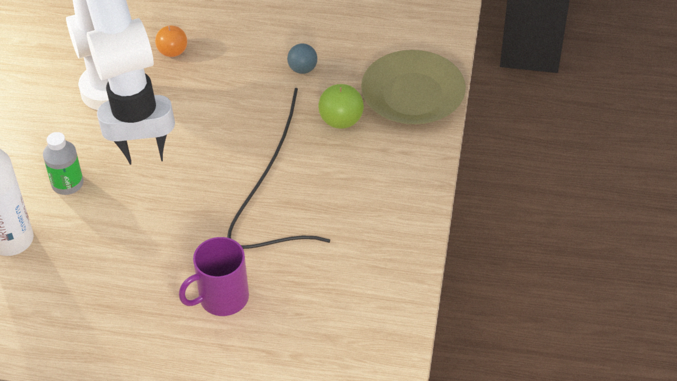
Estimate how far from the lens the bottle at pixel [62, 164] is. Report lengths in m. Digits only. 2.22
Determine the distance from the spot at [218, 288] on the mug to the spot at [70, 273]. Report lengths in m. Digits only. 0.28
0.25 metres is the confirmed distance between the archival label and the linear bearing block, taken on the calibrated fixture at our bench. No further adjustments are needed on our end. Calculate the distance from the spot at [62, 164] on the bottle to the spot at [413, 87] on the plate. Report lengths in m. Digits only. 0.66
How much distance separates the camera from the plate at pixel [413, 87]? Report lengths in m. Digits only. 2.43
